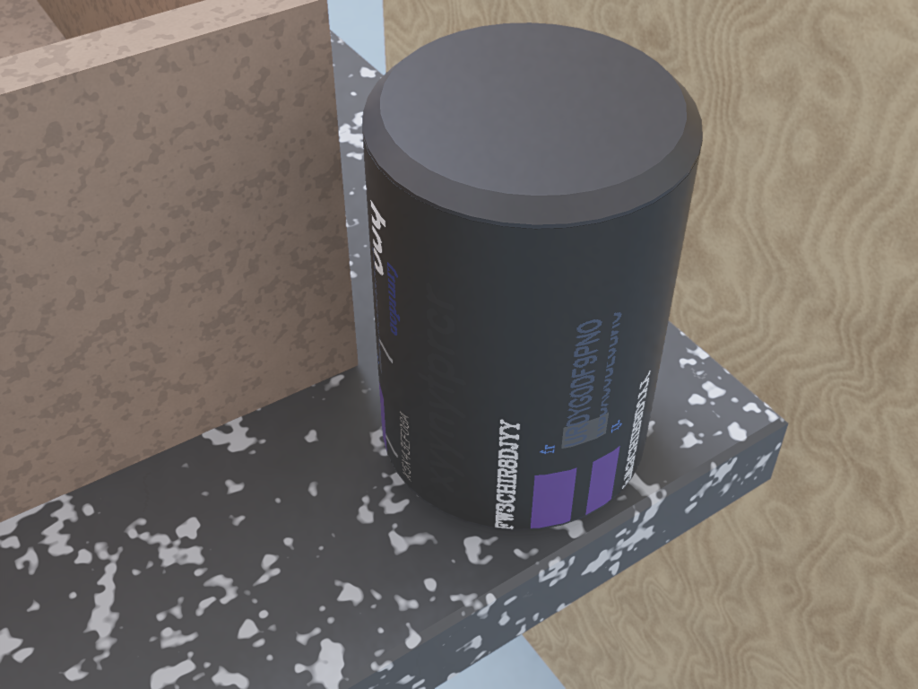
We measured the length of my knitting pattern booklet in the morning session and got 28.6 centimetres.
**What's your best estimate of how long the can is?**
12.5 centimetres.

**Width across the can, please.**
7 centimetres.

